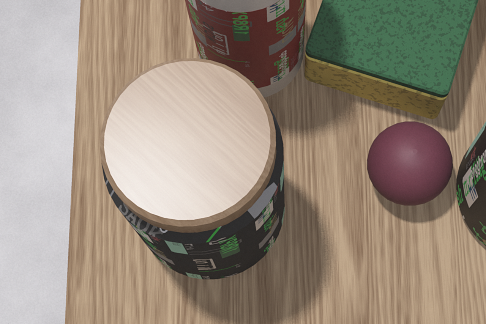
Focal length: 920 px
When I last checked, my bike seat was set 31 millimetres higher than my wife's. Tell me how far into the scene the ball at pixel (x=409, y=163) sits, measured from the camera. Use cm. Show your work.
True size ≈ 3.9 cm
Endpoints: (366, 163), (452, 163)
Apparent size = 452 − 366 = 86 px
Distance = focal length × true size / apparent size = 920 × 3.9 / 86 = 41.7 cm
